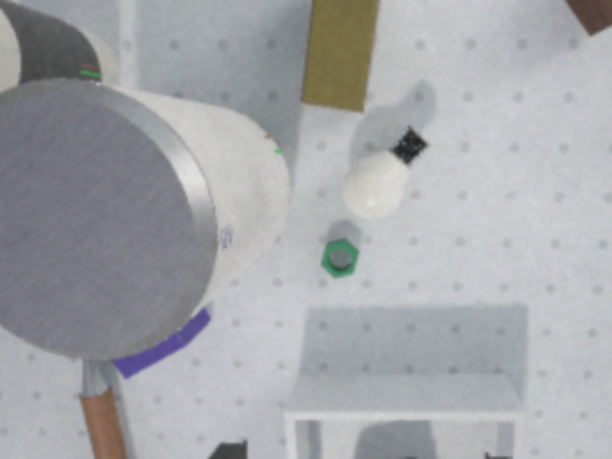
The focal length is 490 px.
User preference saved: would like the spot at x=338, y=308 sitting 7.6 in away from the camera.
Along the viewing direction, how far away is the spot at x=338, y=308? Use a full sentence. Relative to the camera, the spot at x=338, y=308 sits at a depth of 9.4 in.
